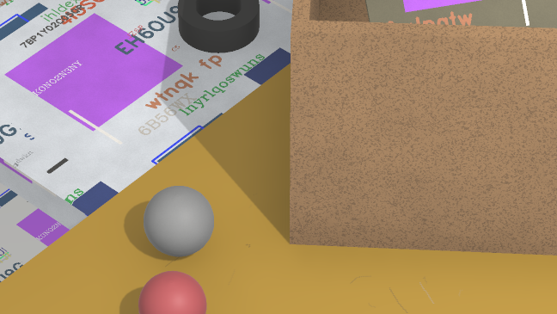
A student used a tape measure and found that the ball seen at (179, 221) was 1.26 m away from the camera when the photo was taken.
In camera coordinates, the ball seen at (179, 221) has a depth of 1.26 m.
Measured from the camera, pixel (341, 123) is 1.23 m away.
